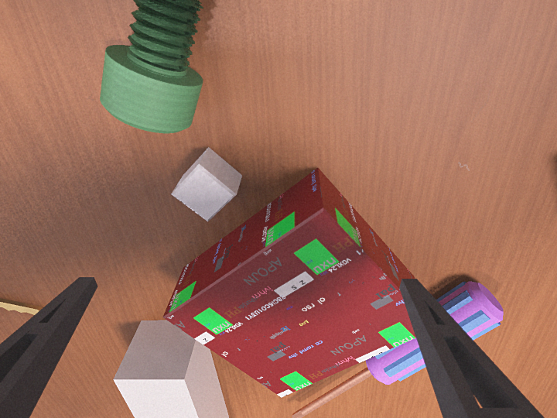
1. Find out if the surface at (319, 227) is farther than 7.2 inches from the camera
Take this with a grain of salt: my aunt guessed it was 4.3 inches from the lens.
no
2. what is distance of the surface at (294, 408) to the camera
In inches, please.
approx. 9.9 inches
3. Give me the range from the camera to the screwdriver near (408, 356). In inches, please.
approx. 7 inches
